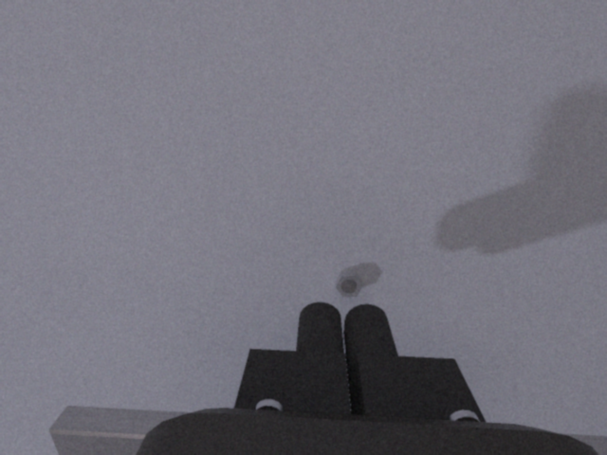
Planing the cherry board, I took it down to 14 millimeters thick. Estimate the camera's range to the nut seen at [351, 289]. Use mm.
About 137 millimeters.

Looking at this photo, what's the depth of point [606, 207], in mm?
About 118 millimeters.

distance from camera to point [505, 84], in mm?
About 107 millimeters.

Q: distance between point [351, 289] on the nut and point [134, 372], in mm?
About 120 millimeters.

